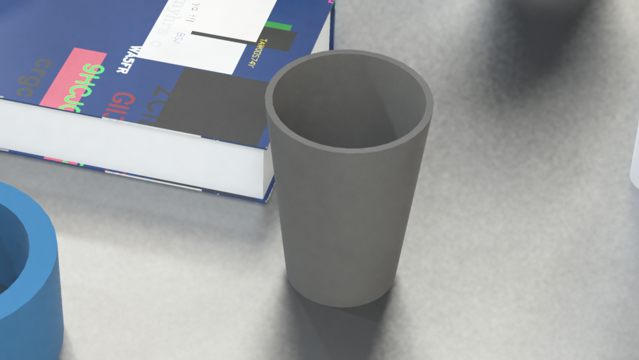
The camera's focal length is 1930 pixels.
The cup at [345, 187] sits 77 cm from the camera.
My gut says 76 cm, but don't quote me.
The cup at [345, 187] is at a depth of 77 cm.
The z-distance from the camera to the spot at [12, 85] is 88.3 cm.
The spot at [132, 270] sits 83.8 cm from the camera.
